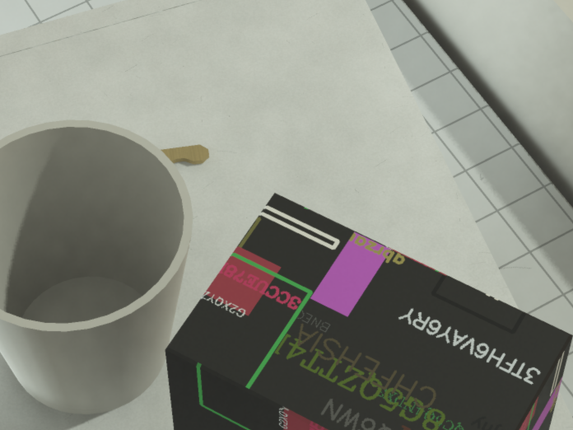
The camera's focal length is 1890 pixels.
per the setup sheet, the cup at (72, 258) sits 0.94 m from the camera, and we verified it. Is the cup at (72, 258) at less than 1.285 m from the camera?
yes

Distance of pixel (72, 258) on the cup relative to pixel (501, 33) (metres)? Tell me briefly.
I get 0.898 m.

